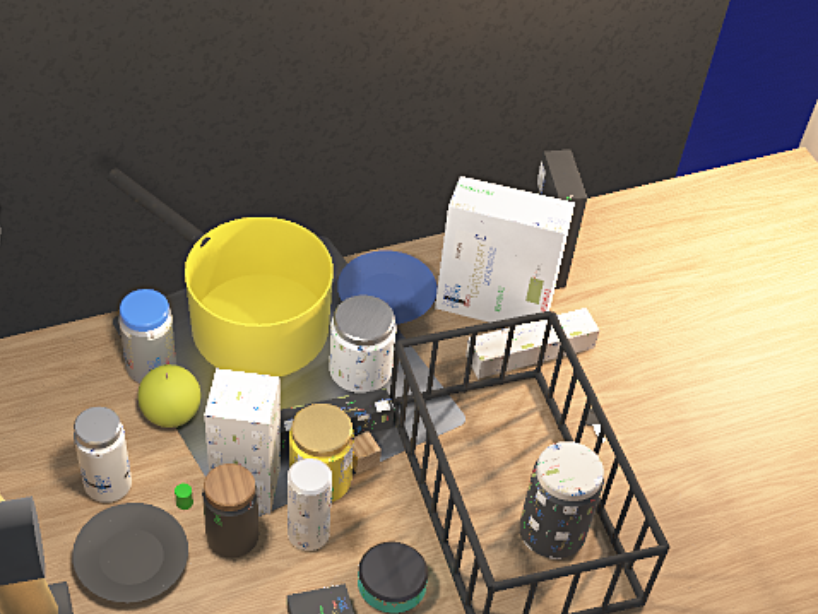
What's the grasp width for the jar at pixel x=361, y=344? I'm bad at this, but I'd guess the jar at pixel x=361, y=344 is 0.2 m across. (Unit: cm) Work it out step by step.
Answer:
Distance from the camera ≈ 179.1 cm
Edge pixels: (331, 344), (392, 344)
Span in pixels = 392 - 331 = 61 px
Focal length ≈ 1370 px
Actual span = distance from the camera × span in pixels / focal length = 179.1 × 61 / 1370 = 8.0 cm
